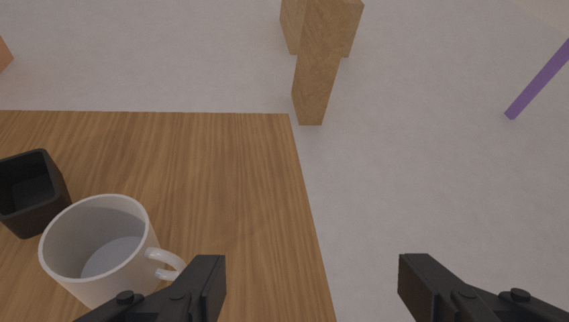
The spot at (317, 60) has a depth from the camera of 1537mm.
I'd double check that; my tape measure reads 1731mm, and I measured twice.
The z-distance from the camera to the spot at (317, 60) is 1731mm.
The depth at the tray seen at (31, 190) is 430mm.
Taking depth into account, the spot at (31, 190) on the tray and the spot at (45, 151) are 63mm apart.
